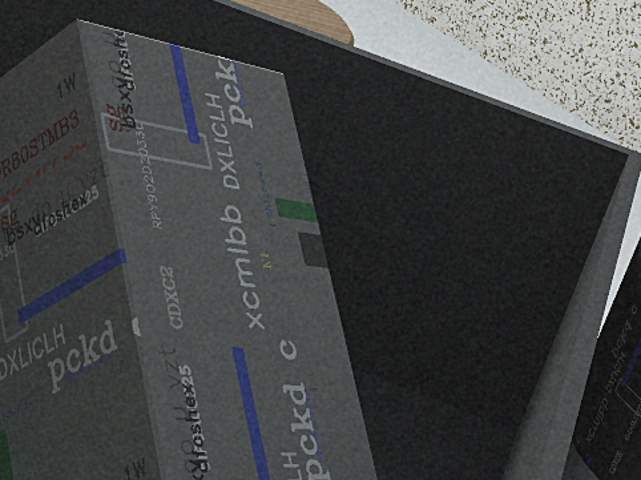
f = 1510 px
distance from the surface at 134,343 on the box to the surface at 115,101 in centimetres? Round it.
From the surface at 134,343 on the box to the surface at 115,101 it is 6cm.
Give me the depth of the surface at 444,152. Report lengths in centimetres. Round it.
The scene depth at the surface at 444,152 is 51cm.
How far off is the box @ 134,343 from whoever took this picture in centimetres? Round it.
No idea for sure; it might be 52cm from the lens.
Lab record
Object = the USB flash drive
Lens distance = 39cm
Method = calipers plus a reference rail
The box @ 134,343 has a depth from the camera of 32cm.
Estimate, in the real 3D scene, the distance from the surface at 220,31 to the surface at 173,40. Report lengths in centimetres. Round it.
Measured point to point, the surface at 220,31 and the surface at 173,40 are 2cm apart.
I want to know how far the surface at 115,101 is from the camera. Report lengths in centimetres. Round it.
Seen from the camera, the surface at 115,101 lies at a depth of 34cm.
